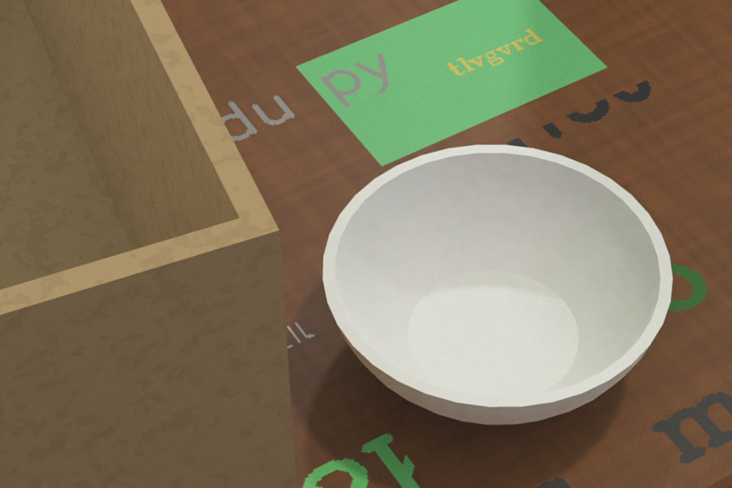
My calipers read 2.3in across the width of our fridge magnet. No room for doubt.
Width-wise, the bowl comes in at 3.4in.
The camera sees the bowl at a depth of 19.5in.
